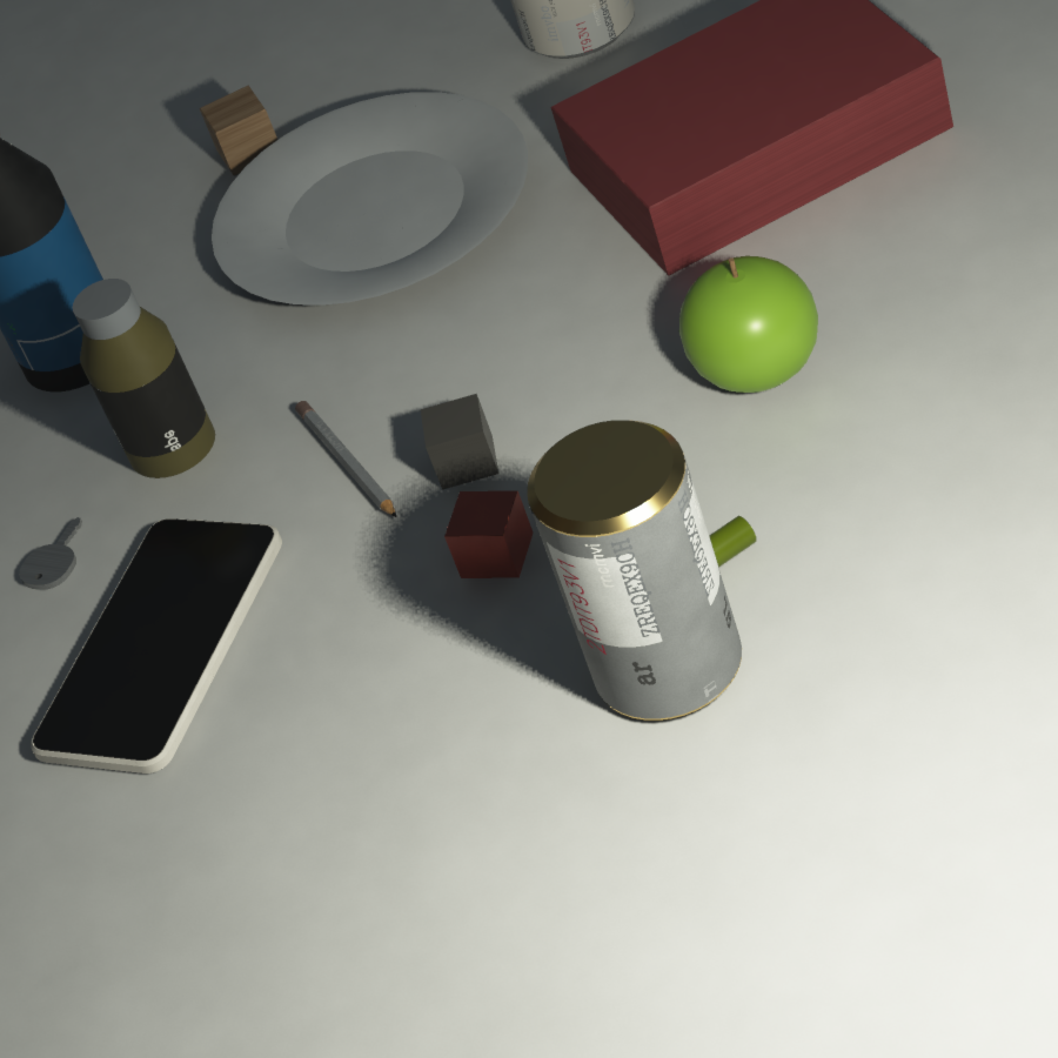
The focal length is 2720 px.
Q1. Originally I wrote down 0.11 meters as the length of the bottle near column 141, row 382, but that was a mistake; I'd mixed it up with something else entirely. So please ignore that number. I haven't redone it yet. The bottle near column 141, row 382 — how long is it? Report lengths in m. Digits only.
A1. 0.107

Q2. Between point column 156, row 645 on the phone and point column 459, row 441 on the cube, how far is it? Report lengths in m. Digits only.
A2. 0.171

